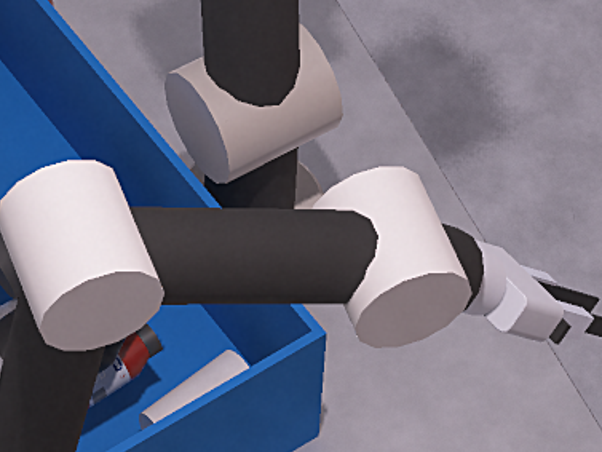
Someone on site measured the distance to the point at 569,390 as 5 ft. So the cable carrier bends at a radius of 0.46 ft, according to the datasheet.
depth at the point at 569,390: 5 ft.
